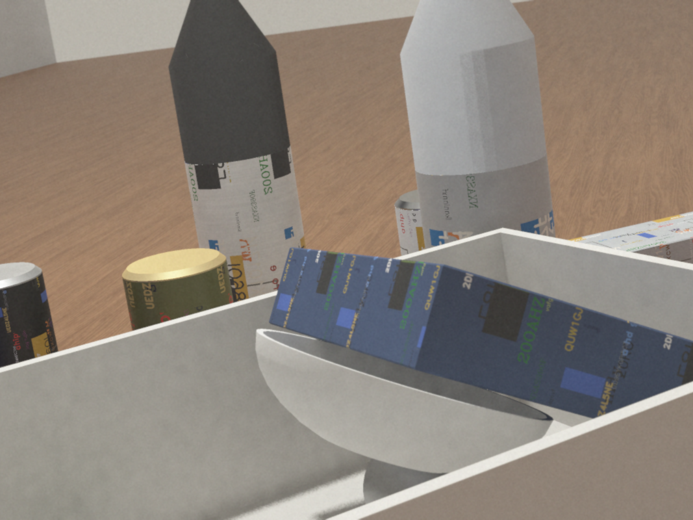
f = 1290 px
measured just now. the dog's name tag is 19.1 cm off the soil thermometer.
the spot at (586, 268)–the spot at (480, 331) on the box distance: 23.9 cm
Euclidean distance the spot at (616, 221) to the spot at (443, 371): 83.3 cm
